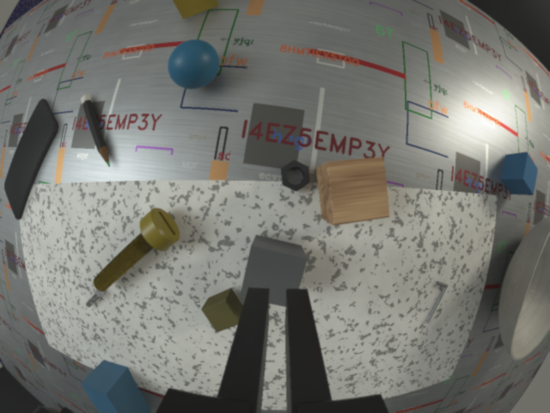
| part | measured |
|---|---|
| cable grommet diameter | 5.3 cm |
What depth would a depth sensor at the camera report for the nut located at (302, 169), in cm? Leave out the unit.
15.9
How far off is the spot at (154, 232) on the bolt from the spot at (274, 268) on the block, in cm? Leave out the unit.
8.4
